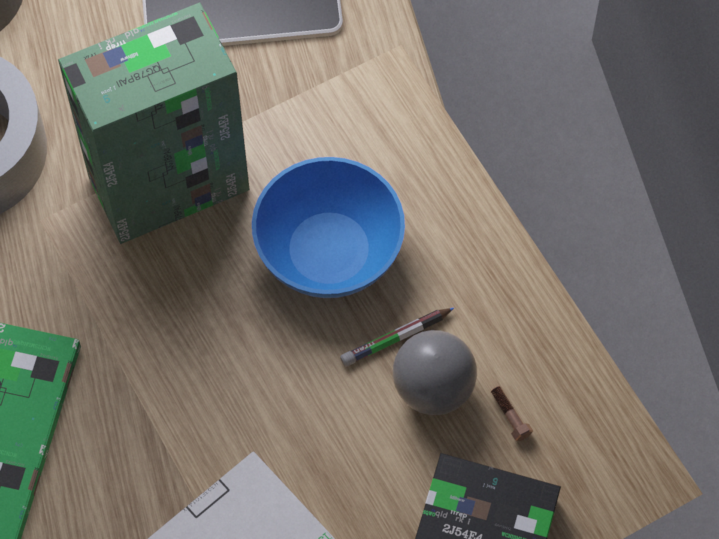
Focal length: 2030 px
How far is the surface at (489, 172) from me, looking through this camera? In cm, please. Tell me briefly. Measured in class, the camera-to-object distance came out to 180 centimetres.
The z-distance from the camera to the surface at (489, 172) is 180 centimetres.

